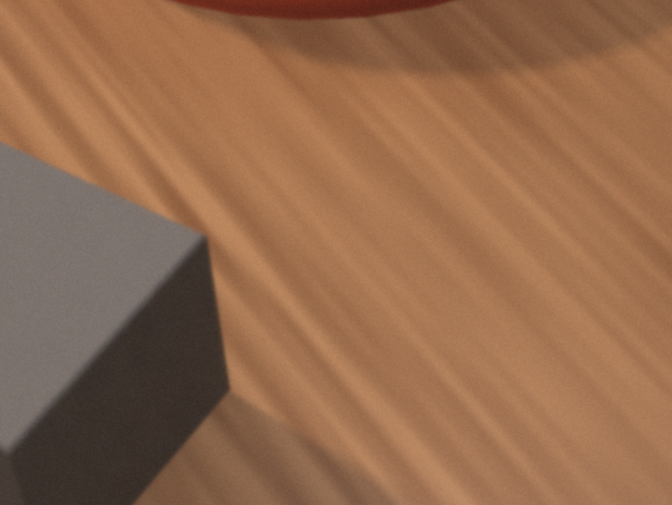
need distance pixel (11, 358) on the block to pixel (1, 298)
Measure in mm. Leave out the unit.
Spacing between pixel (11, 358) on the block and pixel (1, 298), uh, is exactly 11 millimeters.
11
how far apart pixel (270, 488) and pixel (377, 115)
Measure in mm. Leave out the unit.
80
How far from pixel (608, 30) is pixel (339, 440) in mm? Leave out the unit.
101
